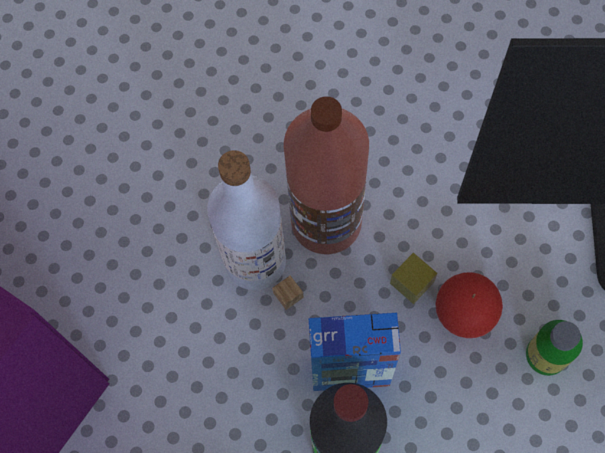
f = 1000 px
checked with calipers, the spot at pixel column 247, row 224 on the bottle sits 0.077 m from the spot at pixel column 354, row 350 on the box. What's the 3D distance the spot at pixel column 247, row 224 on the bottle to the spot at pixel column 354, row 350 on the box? 0.077 m
